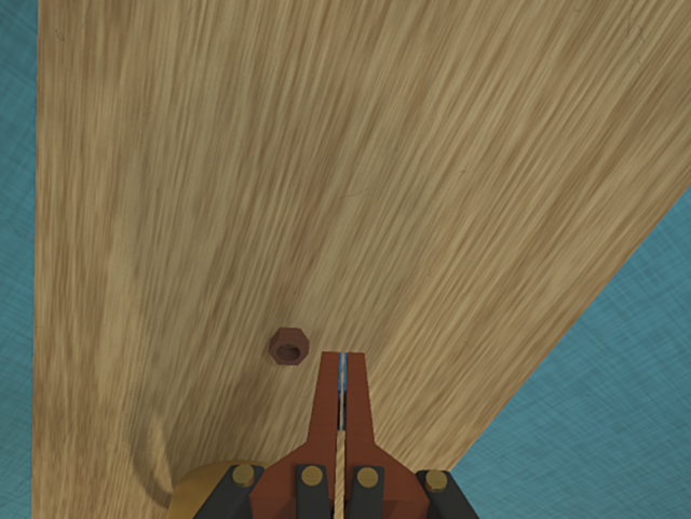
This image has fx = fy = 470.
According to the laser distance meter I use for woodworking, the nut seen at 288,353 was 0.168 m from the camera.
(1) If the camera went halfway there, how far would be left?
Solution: 0.084 m
